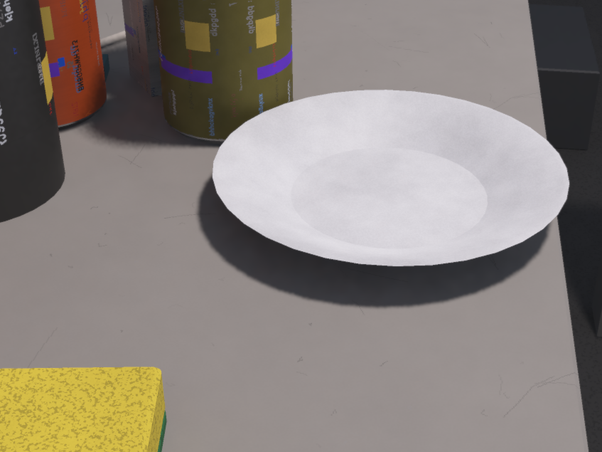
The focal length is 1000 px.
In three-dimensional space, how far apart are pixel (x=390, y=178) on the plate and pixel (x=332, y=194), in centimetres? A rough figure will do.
The distance is about 3 cm.

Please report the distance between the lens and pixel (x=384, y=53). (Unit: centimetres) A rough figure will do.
Maybe 66 cm.

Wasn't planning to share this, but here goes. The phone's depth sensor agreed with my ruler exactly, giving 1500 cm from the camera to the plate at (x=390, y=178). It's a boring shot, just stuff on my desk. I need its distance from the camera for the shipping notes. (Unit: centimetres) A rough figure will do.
That 1500 cm doesn't fit this picture. I'd estimate 52 cm.

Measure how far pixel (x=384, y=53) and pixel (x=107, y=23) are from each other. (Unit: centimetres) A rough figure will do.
I'd say 20 cm.

